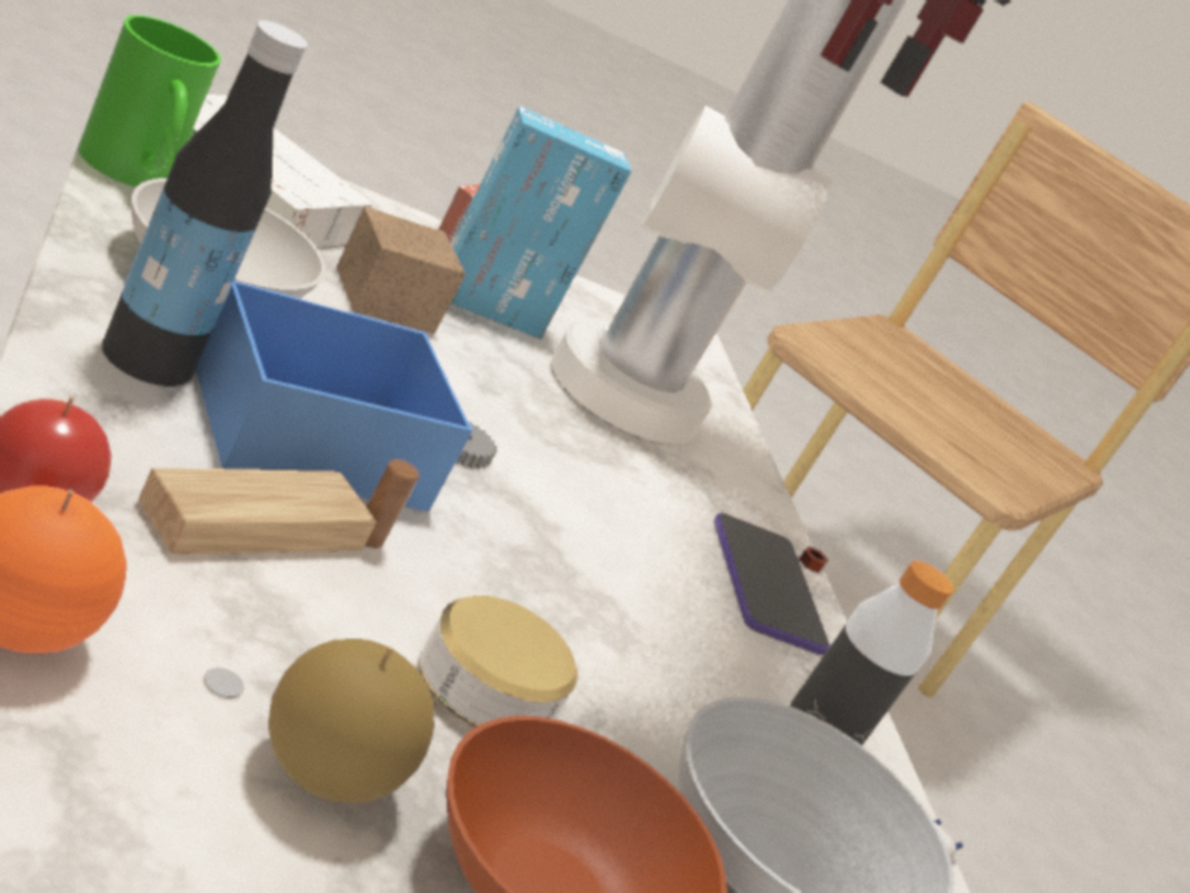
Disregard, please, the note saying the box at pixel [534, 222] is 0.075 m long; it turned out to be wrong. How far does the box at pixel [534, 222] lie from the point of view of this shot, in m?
1.282

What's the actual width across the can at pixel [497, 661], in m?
0.083

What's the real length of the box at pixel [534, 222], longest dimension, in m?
0.171

